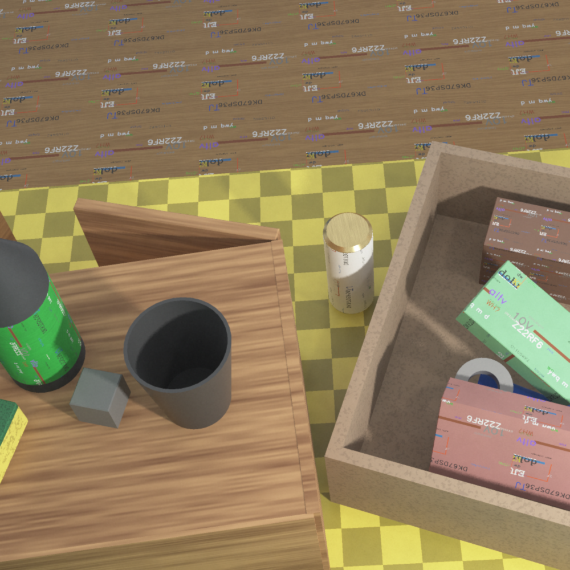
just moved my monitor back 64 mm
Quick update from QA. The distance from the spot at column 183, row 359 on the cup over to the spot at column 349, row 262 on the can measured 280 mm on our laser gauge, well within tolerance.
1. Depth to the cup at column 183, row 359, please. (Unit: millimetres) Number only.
868
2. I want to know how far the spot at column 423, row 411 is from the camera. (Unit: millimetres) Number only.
1098
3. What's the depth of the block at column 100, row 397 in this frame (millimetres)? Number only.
836
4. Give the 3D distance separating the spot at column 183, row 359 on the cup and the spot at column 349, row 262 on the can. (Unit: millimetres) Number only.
280
